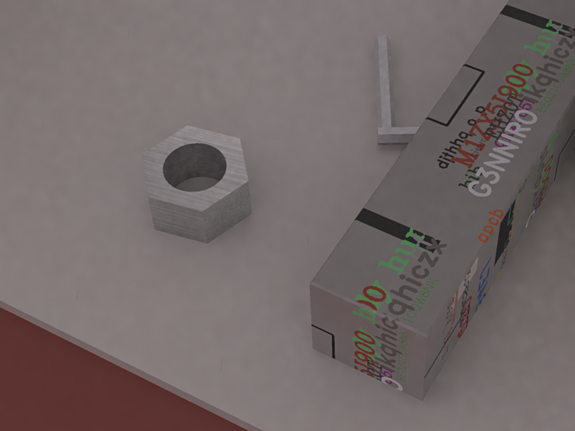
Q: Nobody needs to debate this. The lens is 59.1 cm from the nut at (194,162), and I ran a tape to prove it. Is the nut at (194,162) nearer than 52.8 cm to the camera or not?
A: nope
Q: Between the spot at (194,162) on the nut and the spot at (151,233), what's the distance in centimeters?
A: 4
